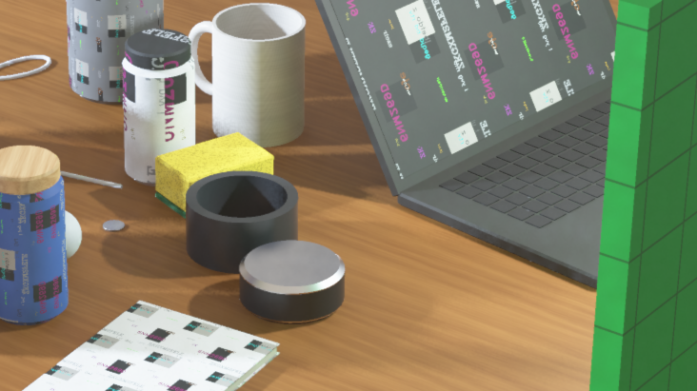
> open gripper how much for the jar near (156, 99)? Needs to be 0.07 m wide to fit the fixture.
Maybe 0.06 m.
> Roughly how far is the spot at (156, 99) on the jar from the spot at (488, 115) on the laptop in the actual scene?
It comes to 0.3 m.
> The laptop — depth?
Roughly 2.49 m.
